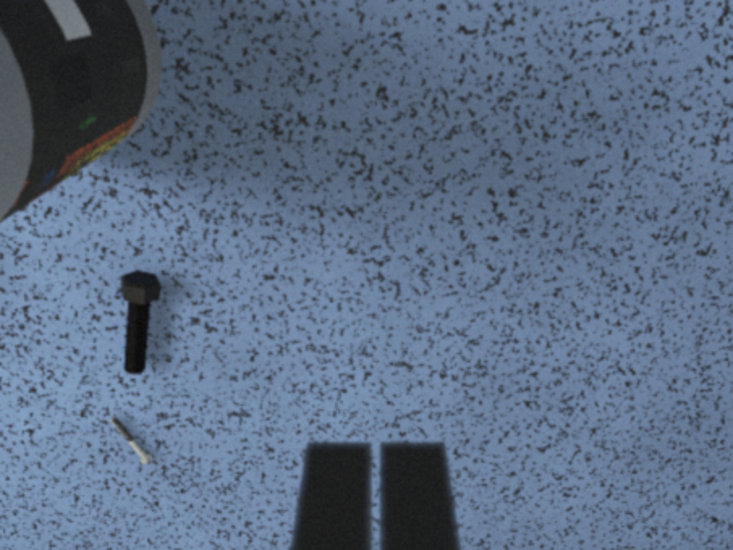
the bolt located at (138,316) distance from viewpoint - 0.246 metres.
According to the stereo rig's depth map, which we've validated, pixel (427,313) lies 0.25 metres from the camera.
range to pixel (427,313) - 0.25 metres.
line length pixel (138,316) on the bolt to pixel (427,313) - 0.107 metres.
